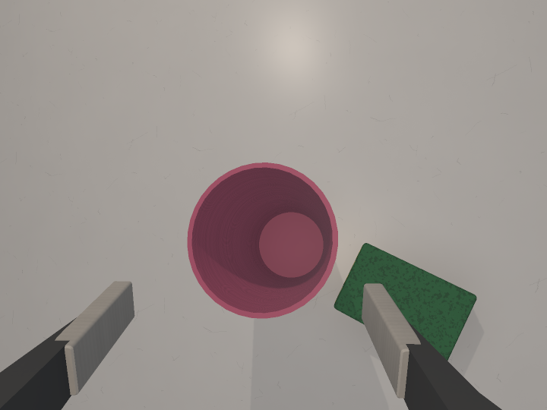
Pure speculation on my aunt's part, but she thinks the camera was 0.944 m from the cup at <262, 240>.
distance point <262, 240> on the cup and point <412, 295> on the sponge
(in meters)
0.129
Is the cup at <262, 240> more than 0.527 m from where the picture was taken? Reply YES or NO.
NO
